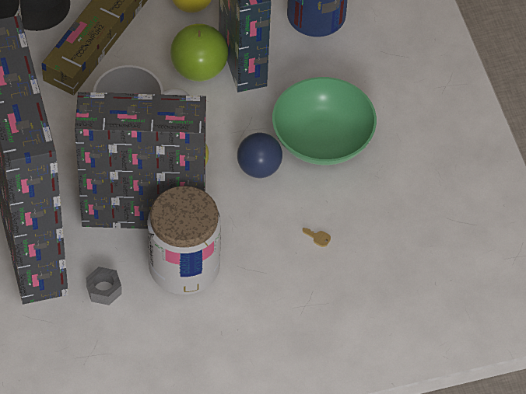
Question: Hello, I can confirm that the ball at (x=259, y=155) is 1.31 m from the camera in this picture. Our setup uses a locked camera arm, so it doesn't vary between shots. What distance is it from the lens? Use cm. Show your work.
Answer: Depth = 131.0 cm, as given
There's nothing to calculate: the depth is 131.0 cm.
